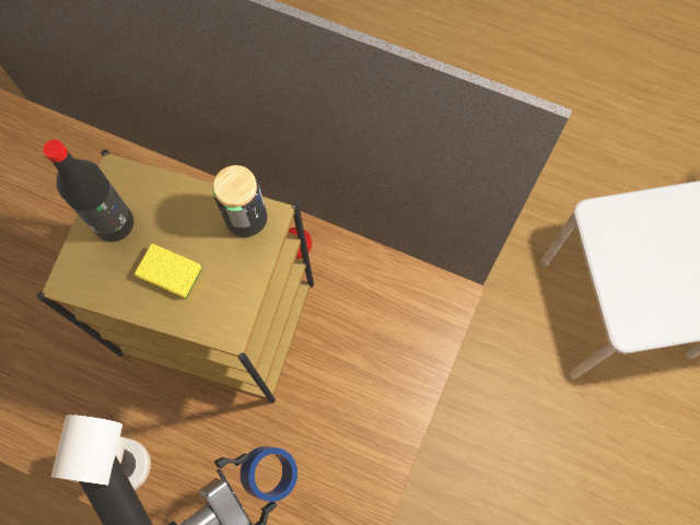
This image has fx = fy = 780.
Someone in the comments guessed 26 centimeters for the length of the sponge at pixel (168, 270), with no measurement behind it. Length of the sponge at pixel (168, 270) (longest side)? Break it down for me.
Depth ≈ 139.0 cm
Edge pixels: (142, 259), (194, 282)
Size in pixels = √((194 - 142)² + (282 - 259)²) = 57 px
Actual size = depth × size in pixels / focal length = 139.0 × 57 / 780 = 10.2 cm
